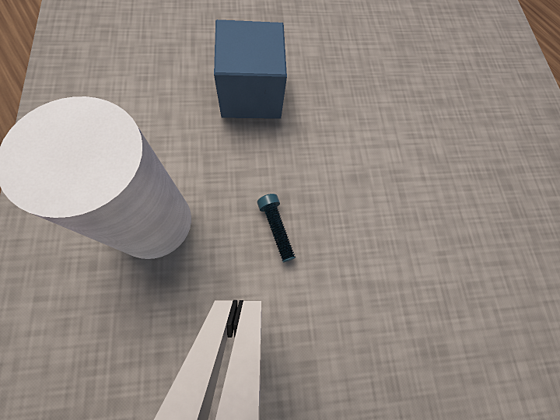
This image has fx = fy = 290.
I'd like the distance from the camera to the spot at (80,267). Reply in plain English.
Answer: About 154 mm.
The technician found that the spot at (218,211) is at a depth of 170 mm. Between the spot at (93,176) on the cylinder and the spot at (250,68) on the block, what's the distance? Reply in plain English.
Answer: 102 mm
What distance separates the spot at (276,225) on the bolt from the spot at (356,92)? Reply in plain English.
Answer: 117 mm
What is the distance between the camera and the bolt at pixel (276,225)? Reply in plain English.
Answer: 160 mm.
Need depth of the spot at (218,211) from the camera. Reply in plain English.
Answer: It's 170 mm.
